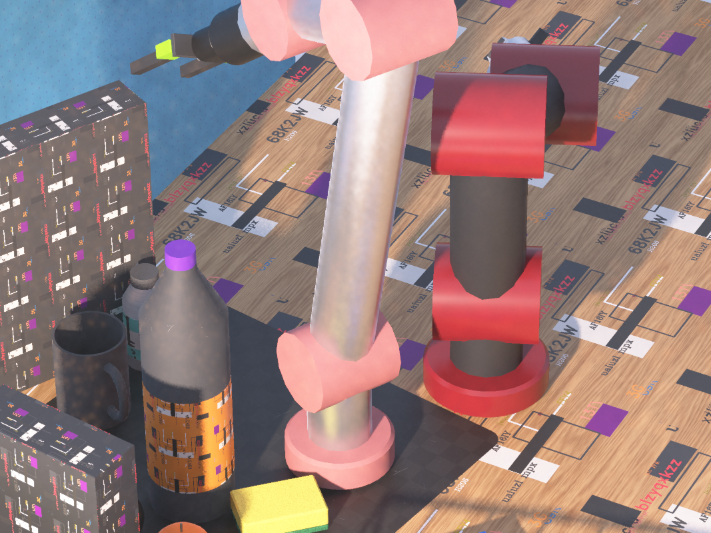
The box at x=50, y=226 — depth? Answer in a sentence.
The box at x=50, y=226 sits about 10.9 feet away.
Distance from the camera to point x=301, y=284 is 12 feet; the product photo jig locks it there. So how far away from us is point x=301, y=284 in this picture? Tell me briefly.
From what you told me, 12 feet.
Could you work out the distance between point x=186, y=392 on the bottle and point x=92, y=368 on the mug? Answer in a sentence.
It comes to 0.7 feet.
